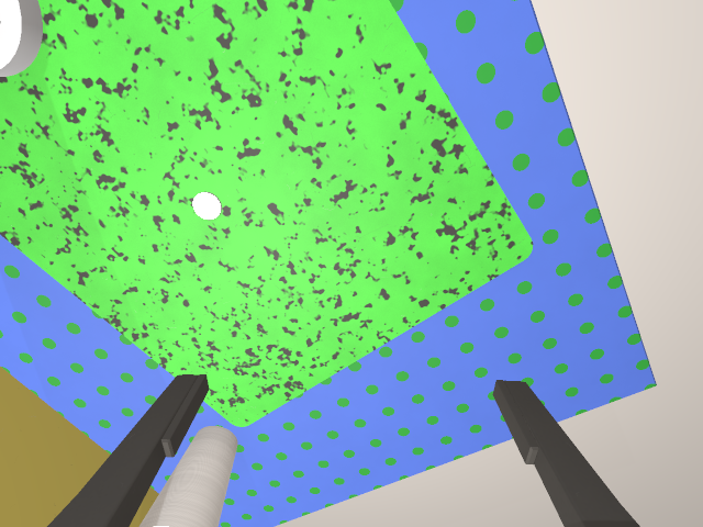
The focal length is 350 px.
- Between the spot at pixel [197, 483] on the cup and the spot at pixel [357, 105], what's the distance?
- 14.5 inches
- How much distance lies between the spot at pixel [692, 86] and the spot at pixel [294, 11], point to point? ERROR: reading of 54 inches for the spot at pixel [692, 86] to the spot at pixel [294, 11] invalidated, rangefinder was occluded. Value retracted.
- 53.2 inches
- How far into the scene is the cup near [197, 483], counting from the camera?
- 13.3 inches
